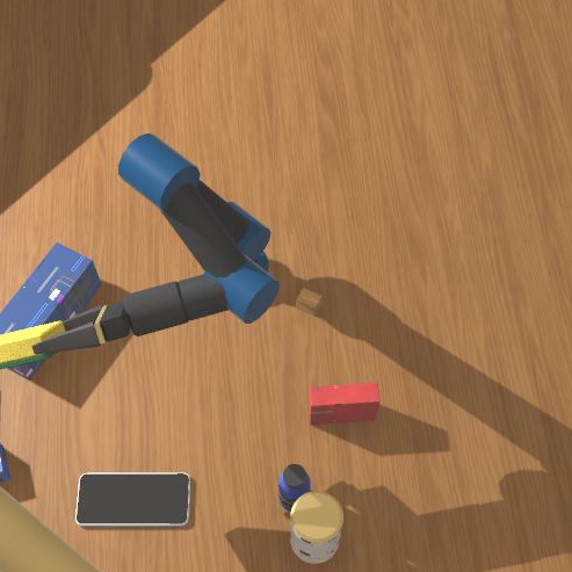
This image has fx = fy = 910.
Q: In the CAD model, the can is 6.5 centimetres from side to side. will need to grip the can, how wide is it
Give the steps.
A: Physical size = 6.5 cm (given)
No estimate is needed, so the answer is 6.5 cm.
